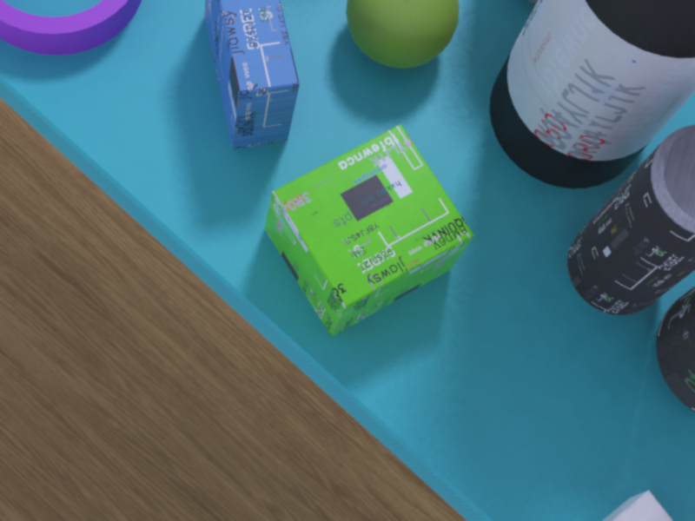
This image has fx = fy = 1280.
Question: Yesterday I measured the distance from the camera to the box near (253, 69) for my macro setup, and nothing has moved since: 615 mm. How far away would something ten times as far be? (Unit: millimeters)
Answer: That would be 6150 mm.

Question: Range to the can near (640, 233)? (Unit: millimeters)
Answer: It's 581 mm away.

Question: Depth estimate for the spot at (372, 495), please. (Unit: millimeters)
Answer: It's 1527 mm away.

